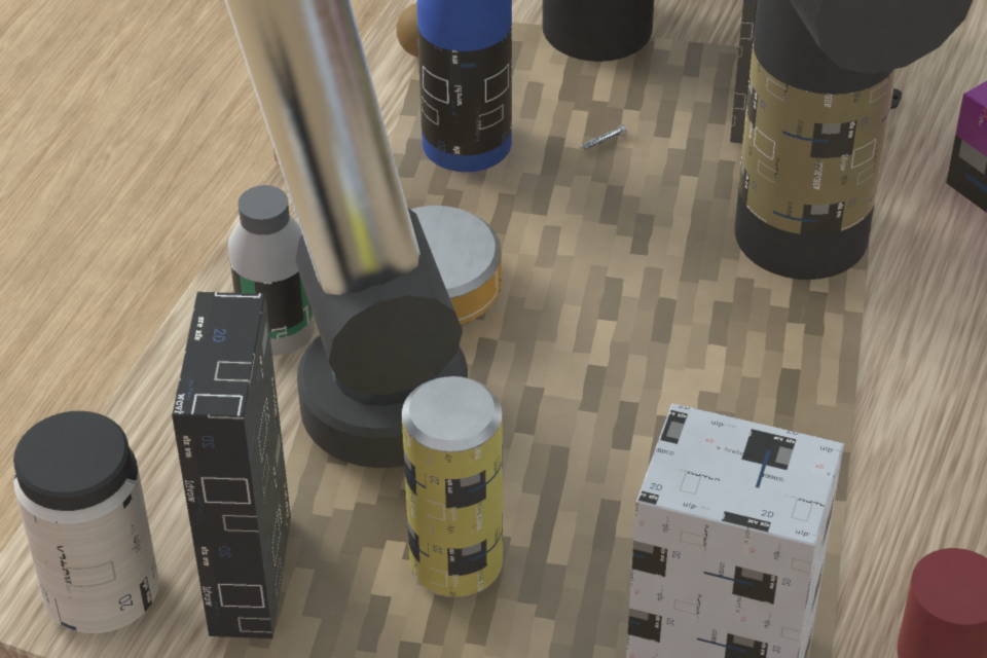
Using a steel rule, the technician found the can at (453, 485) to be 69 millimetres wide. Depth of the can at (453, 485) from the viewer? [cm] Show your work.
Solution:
Physical size = 6.9 cm (from the question)
Opposite edges: (406, 486), (502, 486)
Size in pixels = 502 - 406 = 96 px
Focal length ≈ 2190 px
Depth = focal length × physical size / size in pixels = 2190 × 6.9 / 96 = 157.4 cm
